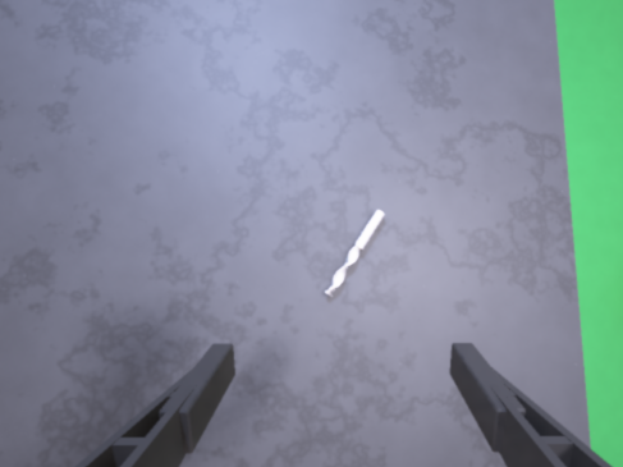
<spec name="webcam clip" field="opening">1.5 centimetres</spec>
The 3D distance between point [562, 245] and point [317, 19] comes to 34.6 centimetres.
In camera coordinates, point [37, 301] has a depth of 30.2 centimetres.
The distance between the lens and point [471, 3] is 36.8 centimetres.
